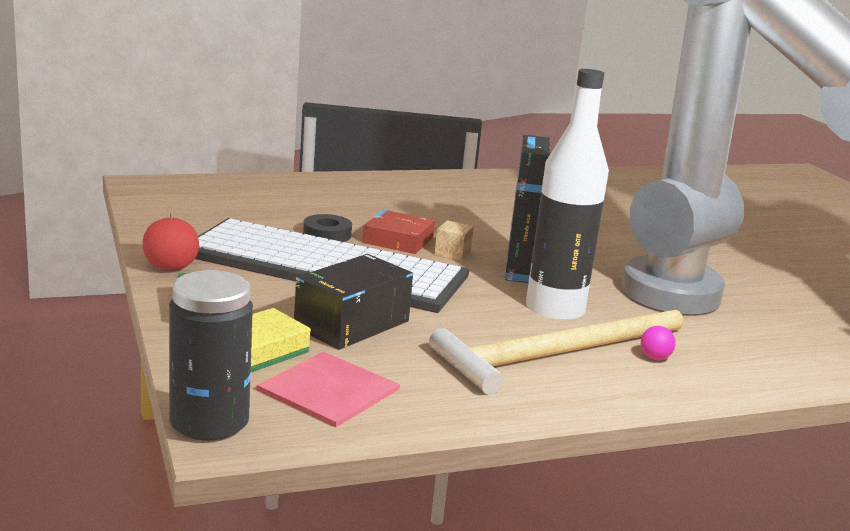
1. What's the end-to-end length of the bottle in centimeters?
30.5
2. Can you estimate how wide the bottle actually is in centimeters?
7.4
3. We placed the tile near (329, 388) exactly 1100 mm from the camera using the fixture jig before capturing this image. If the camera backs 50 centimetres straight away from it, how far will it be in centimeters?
160
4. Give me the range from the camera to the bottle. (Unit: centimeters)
128
